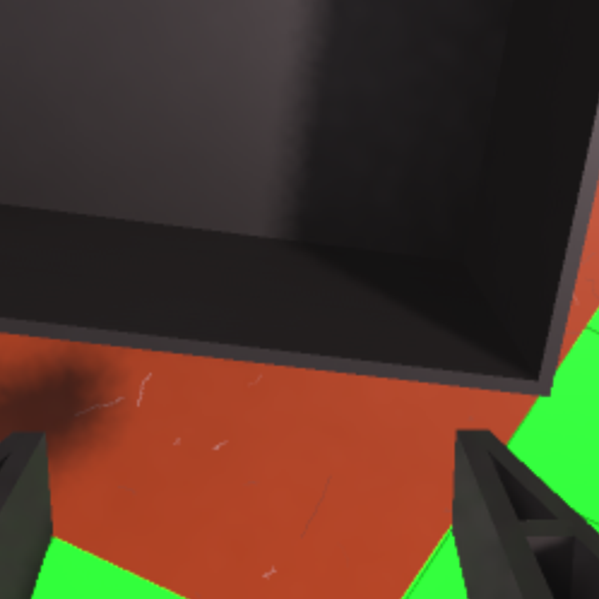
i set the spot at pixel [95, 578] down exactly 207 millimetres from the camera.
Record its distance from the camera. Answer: 207 millimetres.
